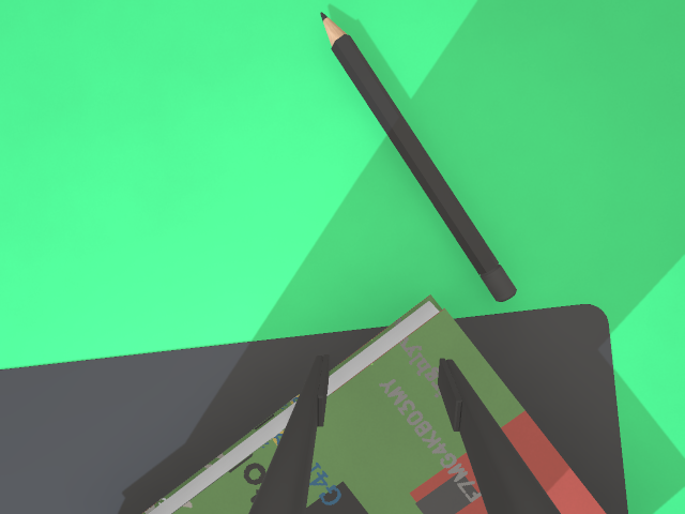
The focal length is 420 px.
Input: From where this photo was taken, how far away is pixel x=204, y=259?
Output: About 17.9 cm.
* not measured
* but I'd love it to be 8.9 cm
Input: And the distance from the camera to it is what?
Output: About 17.9 cm.
